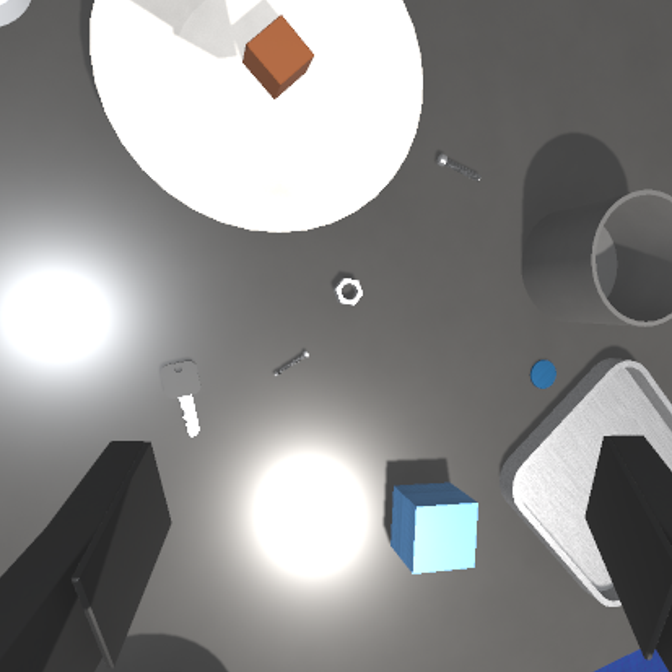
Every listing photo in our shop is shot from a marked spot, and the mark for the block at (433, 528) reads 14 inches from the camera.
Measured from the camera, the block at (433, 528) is 14 inches away.
